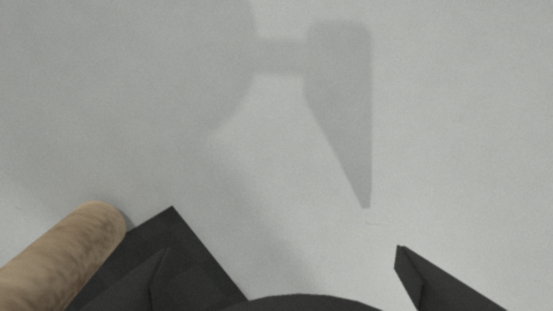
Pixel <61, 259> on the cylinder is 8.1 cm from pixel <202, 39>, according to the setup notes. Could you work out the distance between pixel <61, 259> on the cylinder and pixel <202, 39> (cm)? 8.1 cm.
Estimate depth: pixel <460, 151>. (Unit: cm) 12.1 cm.
